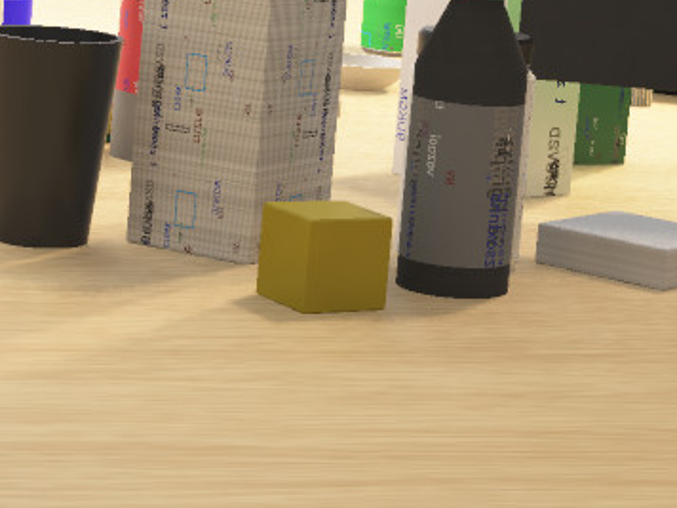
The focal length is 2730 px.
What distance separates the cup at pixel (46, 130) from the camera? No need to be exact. The camera is separated from the cup at pixel (46, 130) by 131 centimeters.
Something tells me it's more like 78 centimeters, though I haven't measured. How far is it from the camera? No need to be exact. The cup at pixel (46, 130) sits 131 centimeters from the camera.
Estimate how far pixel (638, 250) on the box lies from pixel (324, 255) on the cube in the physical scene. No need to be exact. Measured point to point, pixel (324, 255) on the cube and pixel (638, 250) on the box are 20 centimeters apart.
